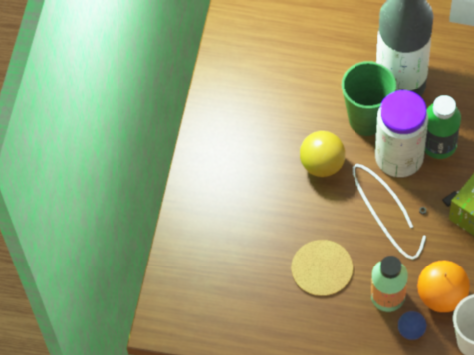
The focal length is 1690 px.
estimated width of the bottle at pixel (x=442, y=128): 5 cm.
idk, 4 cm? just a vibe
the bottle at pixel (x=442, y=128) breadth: 5 cm.
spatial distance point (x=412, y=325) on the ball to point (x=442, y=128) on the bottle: 29 cm.
